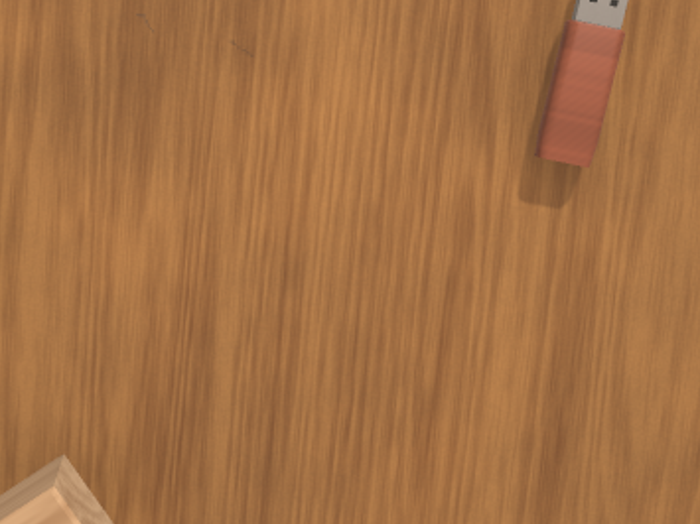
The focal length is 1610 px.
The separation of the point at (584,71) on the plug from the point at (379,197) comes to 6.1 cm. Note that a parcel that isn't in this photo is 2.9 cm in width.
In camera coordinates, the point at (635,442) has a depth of 44.5 cm.
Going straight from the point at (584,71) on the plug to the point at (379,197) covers 6.1 cm.
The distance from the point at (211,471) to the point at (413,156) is 10.1 cm.
